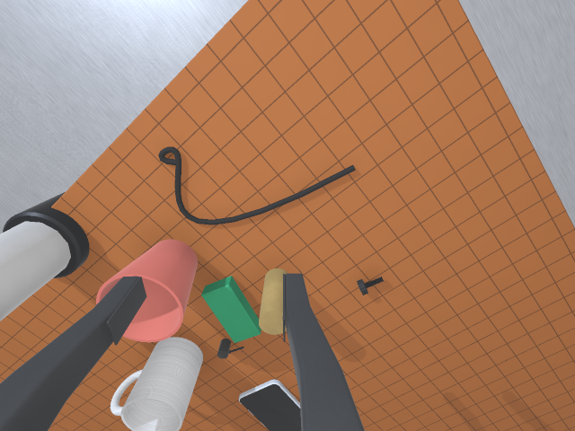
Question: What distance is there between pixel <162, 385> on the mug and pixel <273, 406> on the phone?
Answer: approx. 7.8 in

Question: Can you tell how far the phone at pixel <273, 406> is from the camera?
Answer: approx. 18.8 in

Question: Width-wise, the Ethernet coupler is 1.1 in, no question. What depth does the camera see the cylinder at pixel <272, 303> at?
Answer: approx. 12.7 in

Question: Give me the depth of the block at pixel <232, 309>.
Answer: approx. 15.1 in

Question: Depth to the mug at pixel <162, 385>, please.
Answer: approx. 14.4 in

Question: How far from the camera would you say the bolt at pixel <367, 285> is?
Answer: approx. 14.9 in

